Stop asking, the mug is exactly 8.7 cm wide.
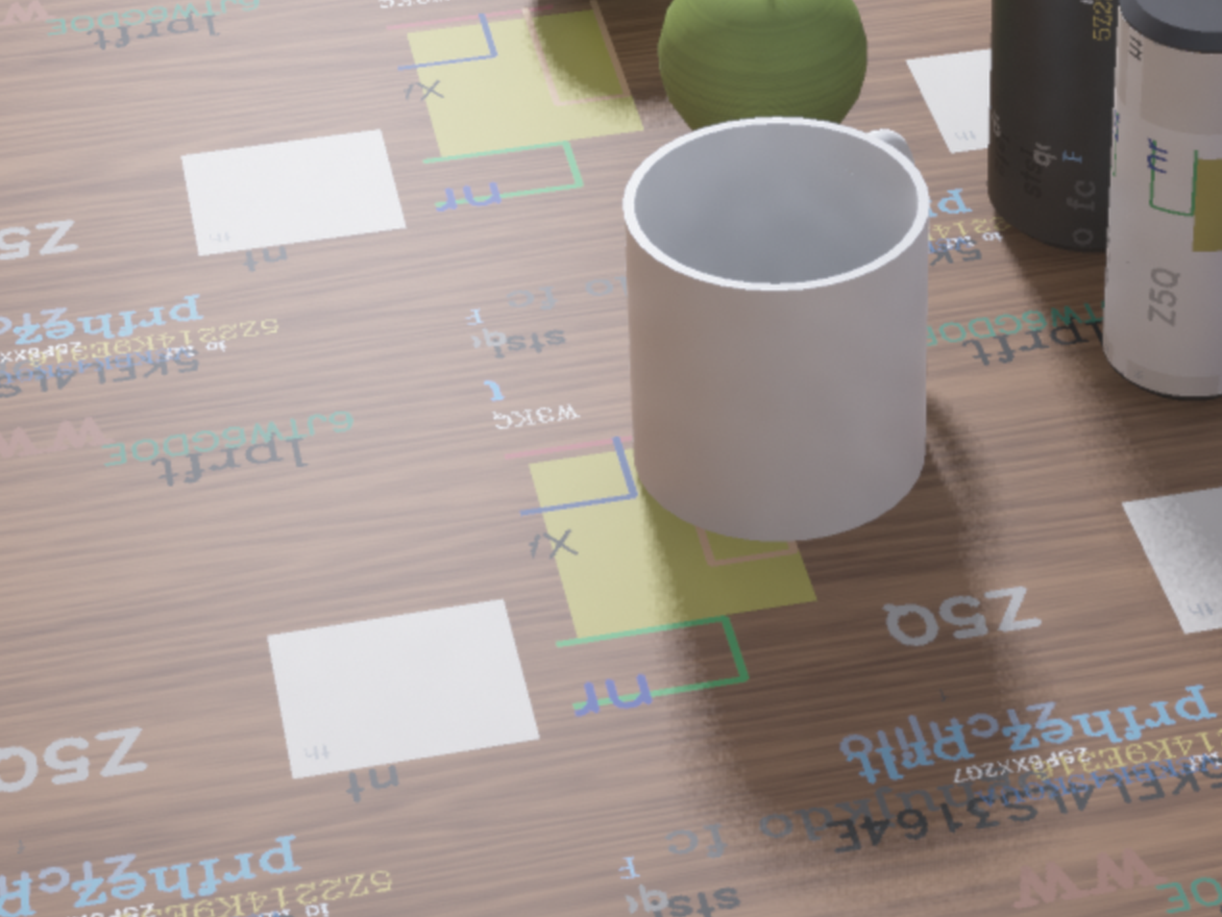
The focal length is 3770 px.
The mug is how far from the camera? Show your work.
Physical span ~ 8.7 cm, as given
Opposite edges: (629, 329), (927, 329)
Span in pixels = 927 - 629 = 298 px
Depth = focal length * physical span / span in pixels = 3770 * 8.7 / 298 = 110.1 cm
